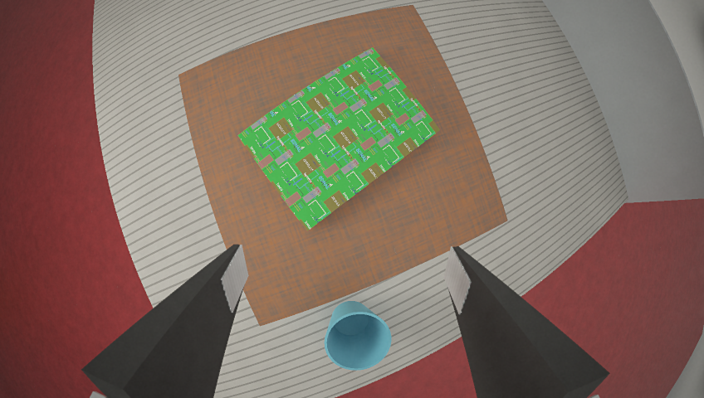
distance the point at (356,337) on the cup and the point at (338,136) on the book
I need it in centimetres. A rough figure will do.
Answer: About 29 cm.
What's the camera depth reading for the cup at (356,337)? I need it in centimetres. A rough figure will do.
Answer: About 39 cm.
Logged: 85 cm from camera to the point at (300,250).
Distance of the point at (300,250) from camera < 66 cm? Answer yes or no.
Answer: No.
